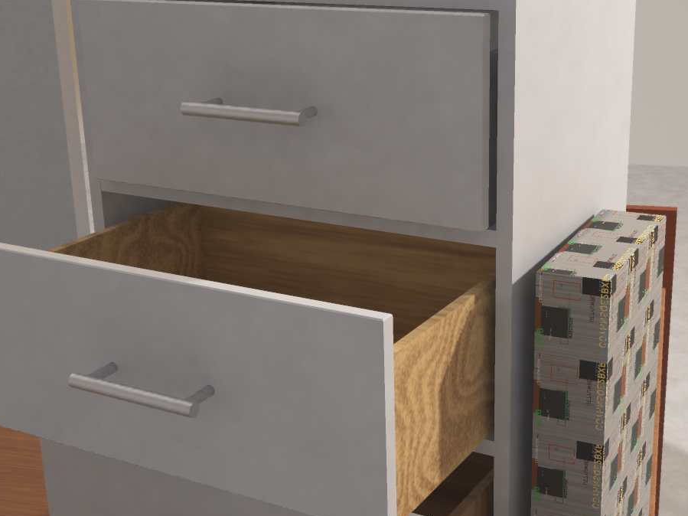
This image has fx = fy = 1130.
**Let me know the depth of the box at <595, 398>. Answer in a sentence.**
It's about 0.82 m away.

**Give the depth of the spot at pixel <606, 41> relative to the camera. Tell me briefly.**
Approximately 0.92 m.

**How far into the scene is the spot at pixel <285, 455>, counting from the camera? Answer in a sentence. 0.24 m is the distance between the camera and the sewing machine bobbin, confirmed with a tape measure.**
Its depth is about 0.77 m.

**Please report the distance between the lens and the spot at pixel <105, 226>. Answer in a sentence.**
It's about 1.02 m away.

